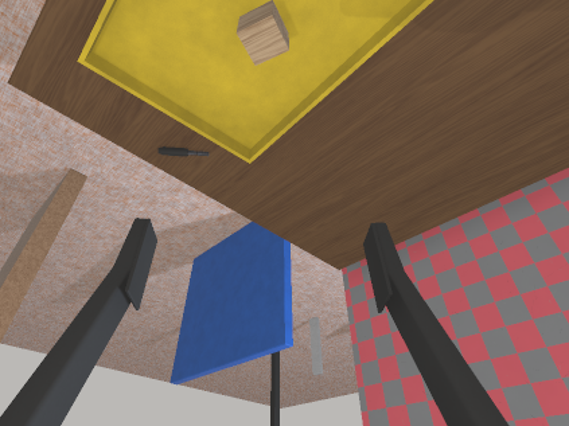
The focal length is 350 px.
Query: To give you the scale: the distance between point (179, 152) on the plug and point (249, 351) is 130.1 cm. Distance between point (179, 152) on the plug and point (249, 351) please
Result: No need to estimate: it's 130.1 cm.
